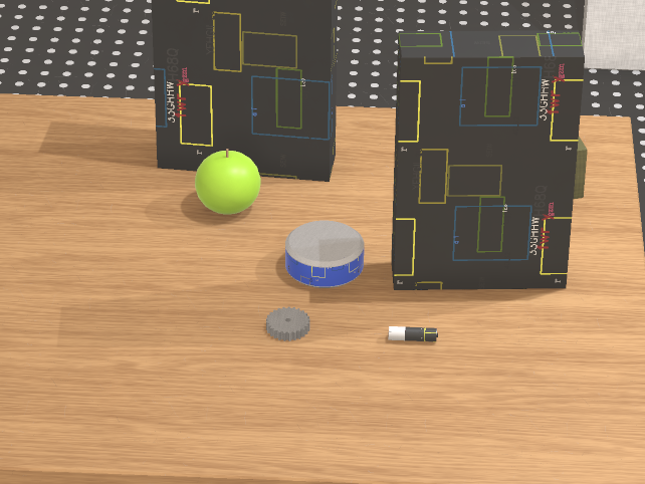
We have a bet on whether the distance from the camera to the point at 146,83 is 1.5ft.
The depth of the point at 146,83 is 14ft.
